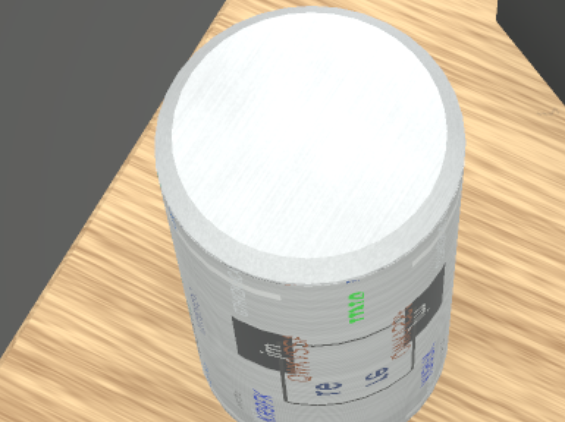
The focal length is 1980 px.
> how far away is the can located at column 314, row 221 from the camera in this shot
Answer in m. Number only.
0.408
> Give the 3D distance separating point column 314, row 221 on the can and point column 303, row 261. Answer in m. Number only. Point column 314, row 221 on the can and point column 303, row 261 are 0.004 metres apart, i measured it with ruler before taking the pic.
0.004
